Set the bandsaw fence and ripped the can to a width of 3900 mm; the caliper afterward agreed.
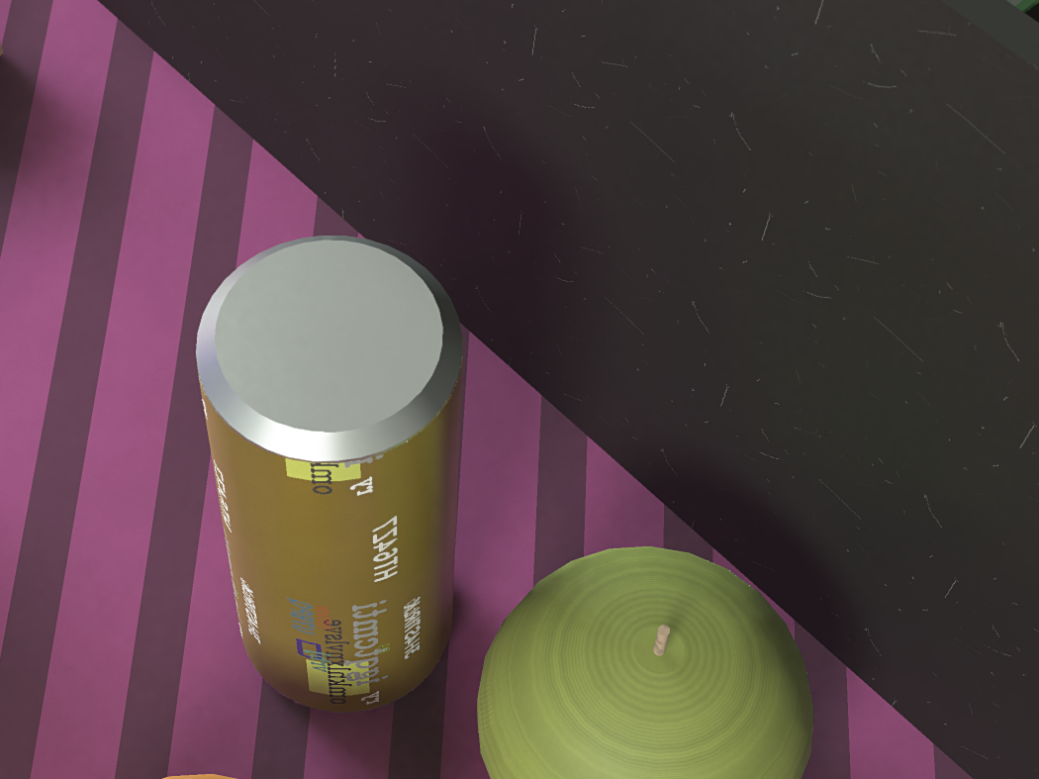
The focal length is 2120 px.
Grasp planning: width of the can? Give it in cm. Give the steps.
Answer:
3900 mm can't be right, so I'll go by the picture.
Depth ~ 44.0 cm
Edges: (215, 474), (457, 474)
Size in pixels = 457 - 215 = 242 px
Actual size = depth * size in pixels / focal length = 44.0 * 242 / 2120 = 5.0 cm
